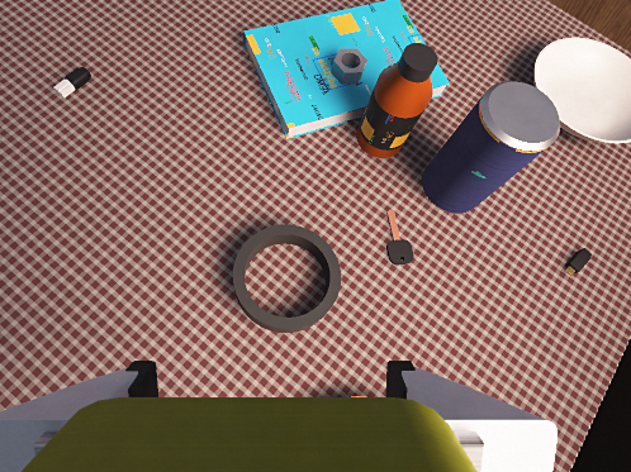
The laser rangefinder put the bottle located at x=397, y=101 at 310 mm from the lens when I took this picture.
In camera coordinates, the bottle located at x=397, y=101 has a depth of 310 mm.
